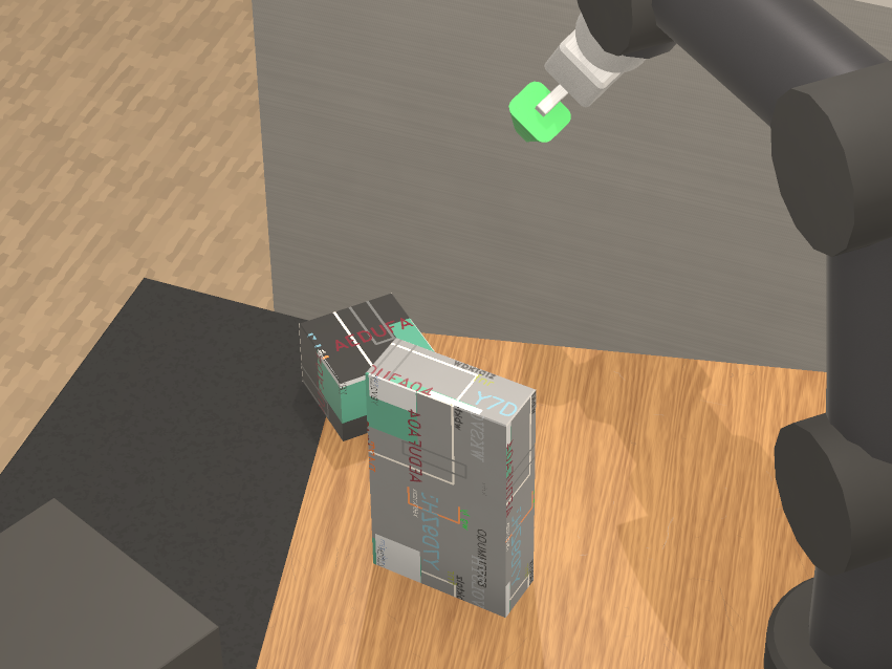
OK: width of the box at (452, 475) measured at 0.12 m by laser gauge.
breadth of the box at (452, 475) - 0.12 m
